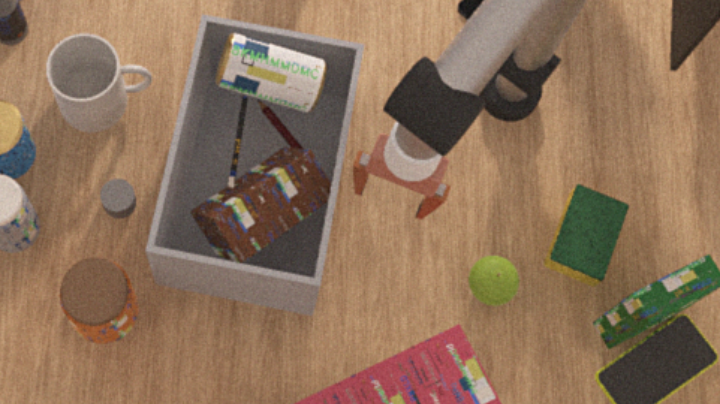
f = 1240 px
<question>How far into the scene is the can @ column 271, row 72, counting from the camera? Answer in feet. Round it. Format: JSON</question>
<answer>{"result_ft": 5}</answer>
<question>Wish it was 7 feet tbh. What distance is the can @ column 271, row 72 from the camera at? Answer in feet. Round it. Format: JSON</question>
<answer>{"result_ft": 5}</answer>
